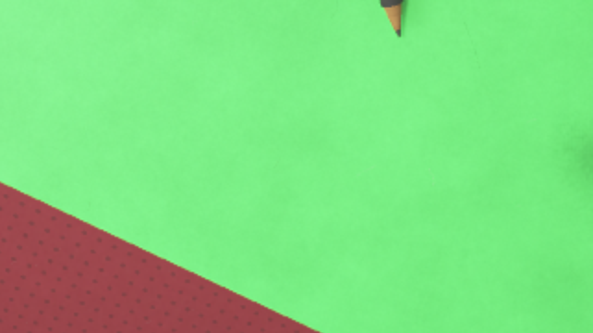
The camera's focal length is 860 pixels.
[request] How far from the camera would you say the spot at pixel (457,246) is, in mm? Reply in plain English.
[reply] Relative to the camera, the spot at pixel (457,246) sits at a depth of 385 mm.
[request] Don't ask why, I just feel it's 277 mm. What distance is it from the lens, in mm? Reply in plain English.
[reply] The camera sees the spot at pixel (457,246) at a depth of 385 mm.
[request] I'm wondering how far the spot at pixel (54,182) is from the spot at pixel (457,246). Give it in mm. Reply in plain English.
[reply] A straight line from the spot at pixel (457,246) to the spot at pixel (54,182) would be 178 mm long.
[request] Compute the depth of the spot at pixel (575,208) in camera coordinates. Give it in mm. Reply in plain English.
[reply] The spot at pixel (575,208) sits 374 mm from the camera.
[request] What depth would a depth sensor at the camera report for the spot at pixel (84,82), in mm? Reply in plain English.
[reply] Measured from the camera, the spot at pixel (84,82) is 352 mm away.
